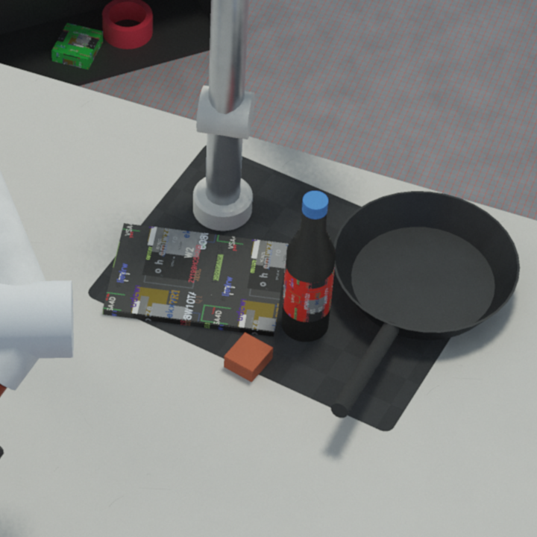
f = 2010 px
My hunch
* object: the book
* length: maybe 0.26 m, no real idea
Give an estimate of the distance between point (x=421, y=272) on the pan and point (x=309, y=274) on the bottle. The distance is about 0.23 m.
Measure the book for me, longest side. Looks like 0.22 m.
